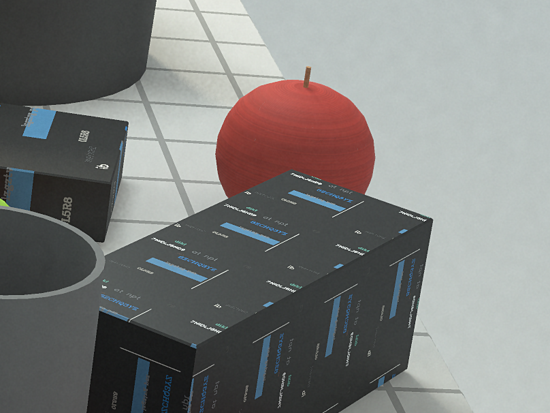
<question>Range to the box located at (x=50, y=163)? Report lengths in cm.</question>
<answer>116.5</answer>
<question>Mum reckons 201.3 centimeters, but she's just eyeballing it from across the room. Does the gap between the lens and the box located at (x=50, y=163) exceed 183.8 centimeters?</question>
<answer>No</answer>
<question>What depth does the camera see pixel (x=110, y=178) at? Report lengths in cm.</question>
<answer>115.9</answer>
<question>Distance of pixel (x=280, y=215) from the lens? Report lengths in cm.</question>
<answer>103.3</answer>
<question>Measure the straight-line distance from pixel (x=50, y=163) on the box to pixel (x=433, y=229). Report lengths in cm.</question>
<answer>181.8</answer>
